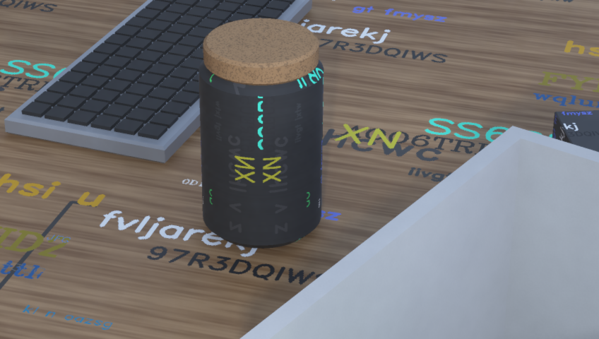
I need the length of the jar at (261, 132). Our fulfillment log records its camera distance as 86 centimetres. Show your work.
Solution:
Distance: about 86.0 cm (as stated)
Endpoints: (261, 18), (261, 248)
Span in pixels = 248 - 18 = 230 px
Focal length: about 1550 px
Physical span = distance * span in pixels / focal length = 86.0 * 230 / 1550 = 12.8 cm
